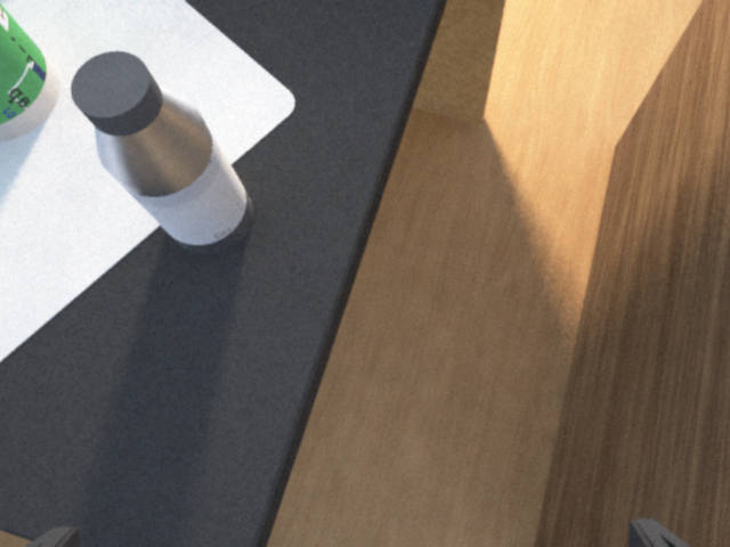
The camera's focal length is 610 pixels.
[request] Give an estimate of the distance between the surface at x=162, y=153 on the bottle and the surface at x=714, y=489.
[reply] The 3D distance between the surface at x=162, y=153 on the bottle and the surface at x=714, y=489 comes to 0.42 metres.
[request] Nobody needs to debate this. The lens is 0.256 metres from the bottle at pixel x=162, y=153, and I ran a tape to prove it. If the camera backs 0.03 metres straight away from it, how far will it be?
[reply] That would be 0.286 metres.
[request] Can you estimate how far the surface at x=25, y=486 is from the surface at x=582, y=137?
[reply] The 3D distance between the surface at x=582, y=137 and the surface at x=25, y=486 comes to 1.103 metres.
